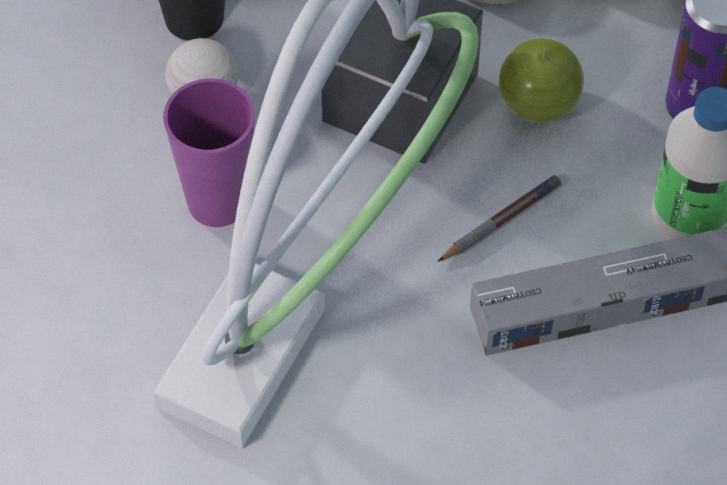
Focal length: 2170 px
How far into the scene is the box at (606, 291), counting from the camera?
5.2ft.
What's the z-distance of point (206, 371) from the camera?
5.1ft.
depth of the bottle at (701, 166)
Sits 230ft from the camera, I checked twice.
I think there's been a mix-up: it looks like 5.1ft, not 230ft.
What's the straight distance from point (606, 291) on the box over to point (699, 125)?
0.5ft.
